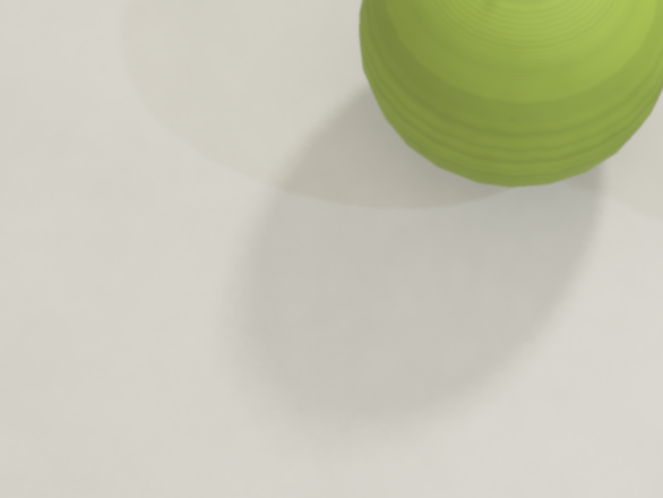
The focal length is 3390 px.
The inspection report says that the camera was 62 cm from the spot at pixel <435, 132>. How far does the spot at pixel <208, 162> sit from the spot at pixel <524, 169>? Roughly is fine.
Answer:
About 7 cm
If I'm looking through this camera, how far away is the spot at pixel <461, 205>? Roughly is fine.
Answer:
About 65 cm
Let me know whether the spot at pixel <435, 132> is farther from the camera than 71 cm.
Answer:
No
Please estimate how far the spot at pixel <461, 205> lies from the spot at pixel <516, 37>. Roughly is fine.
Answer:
About 5 cm
